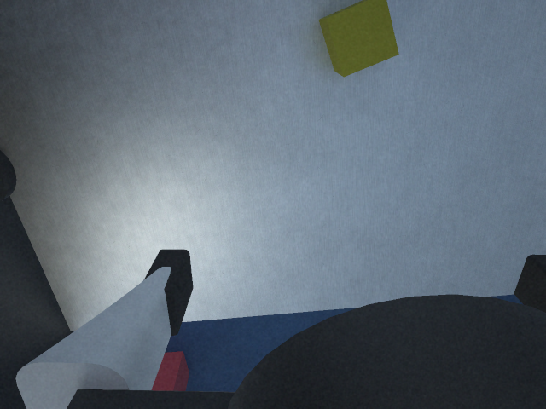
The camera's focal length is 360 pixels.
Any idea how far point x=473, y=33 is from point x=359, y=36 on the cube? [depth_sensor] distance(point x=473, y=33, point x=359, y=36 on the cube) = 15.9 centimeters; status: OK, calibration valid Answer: 15.9 centimeters
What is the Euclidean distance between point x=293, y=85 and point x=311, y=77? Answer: I get 2.4 centimeters.
